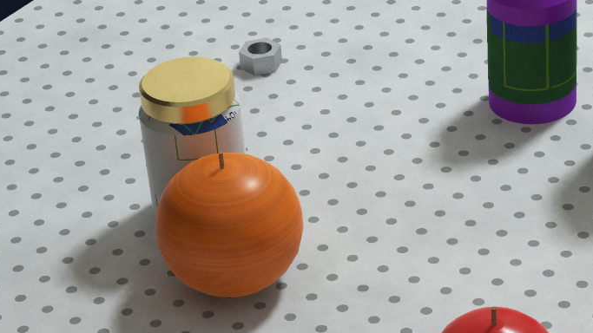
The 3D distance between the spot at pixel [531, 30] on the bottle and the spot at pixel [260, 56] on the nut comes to 0.203 meters.
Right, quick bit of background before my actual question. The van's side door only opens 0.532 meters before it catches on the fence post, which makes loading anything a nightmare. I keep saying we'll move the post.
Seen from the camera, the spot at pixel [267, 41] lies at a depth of 1.251 meters.
